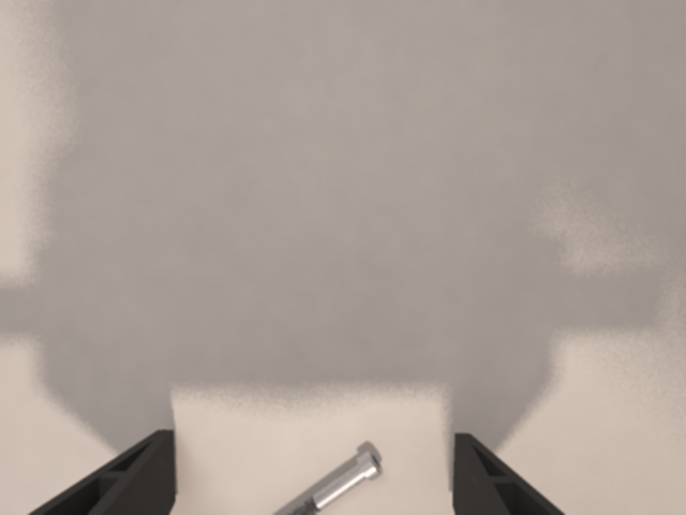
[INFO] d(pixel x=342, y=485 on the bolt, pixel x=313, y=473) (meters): 0.006
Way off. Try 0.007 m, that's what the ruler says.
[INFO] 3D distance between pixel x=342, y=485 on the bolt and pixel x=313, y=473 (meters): 0.007
